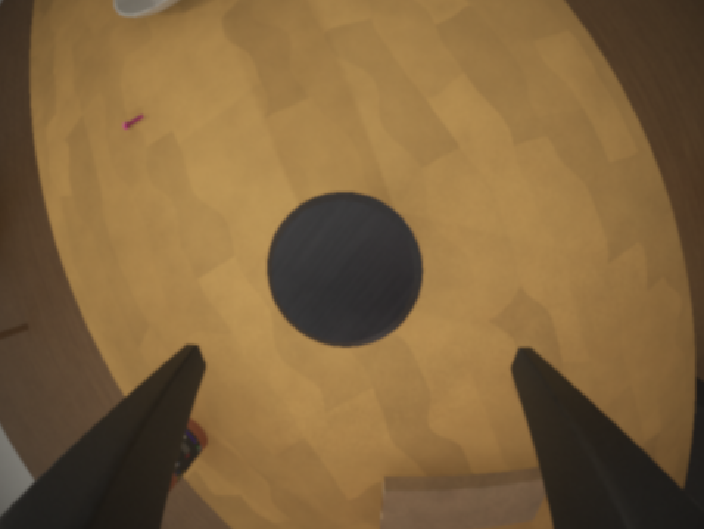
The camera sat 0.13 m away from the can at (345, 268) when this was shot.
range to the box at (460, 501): 0.25 m
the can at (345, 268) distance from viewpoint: 0.13 m
